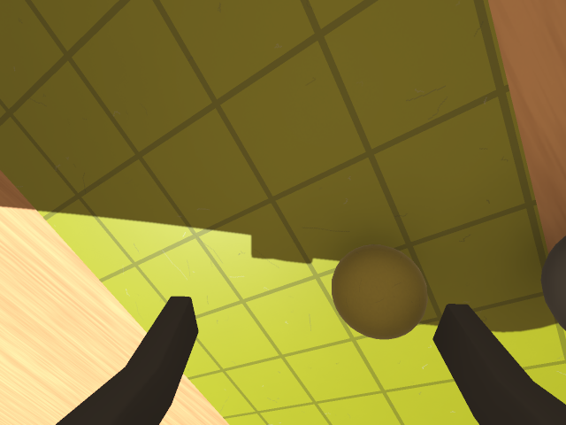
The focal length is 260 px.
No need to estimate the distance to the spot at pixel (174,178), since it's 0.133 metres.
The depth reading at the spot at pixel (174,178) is 0.133 metres.
